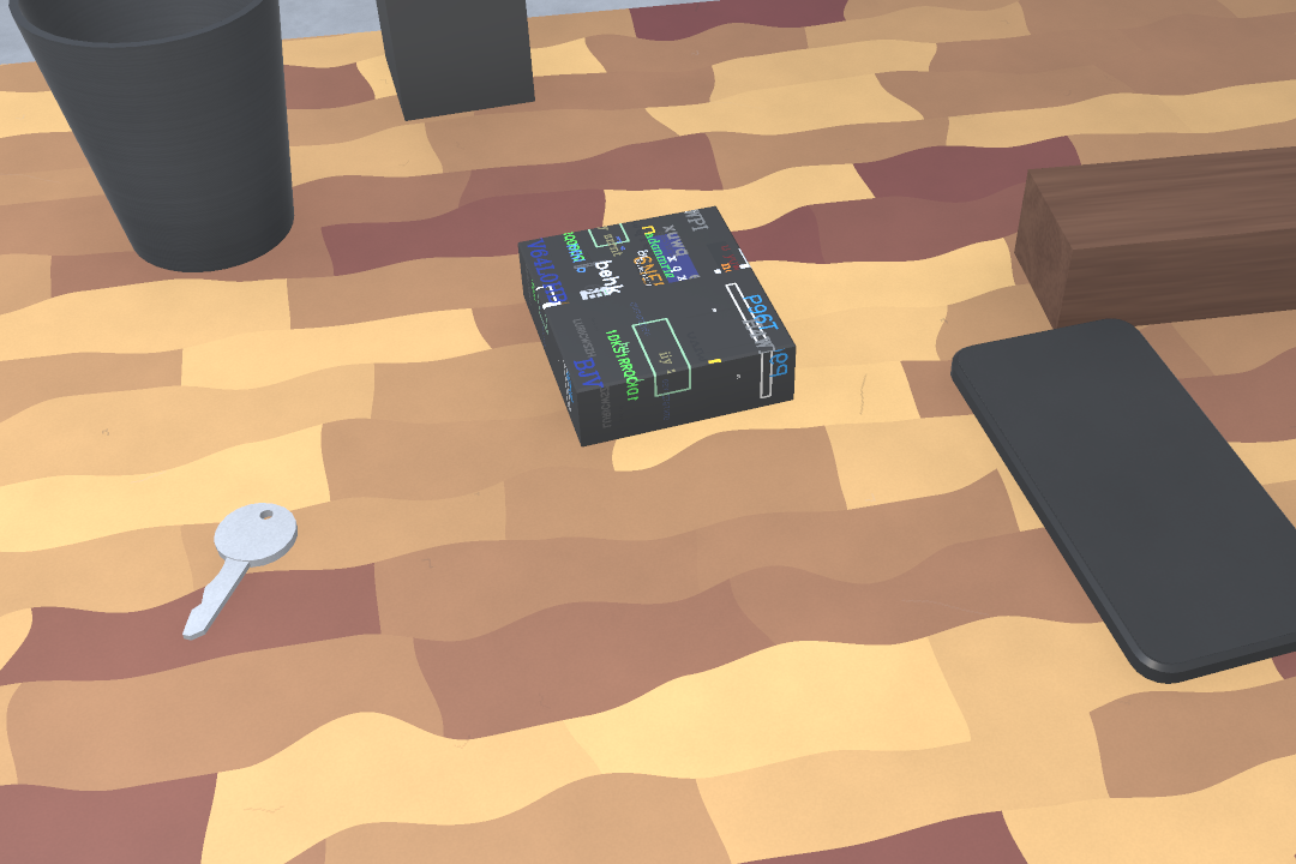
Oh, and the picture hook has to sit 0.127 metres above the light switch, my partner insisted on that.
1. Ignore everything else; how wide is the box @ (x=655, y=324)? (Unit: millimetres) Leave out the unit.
78
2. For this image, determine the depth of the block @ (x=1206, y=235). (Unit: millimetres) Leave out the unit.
516
